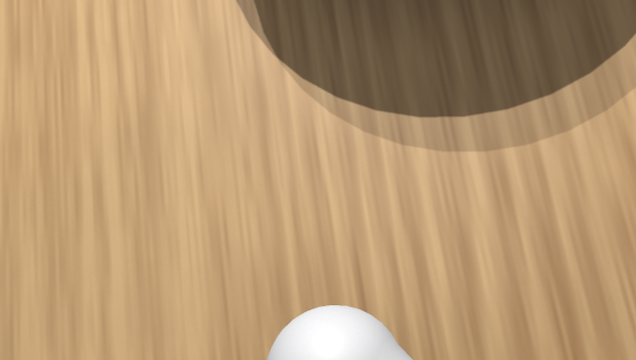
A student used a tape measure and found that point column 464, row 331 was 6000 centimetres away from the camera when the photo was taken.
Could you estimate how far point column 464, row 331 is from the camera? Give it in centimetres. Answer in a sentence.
6000 centimetres can't be right. It looks like about 24.6 centimetres.

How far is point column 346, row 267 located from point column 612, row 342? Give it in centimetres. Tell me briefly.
Approximately 9.7 centimetres.

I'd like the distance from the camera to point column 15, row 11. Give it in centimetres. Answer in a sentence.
I'd estimate 32 centimetres.

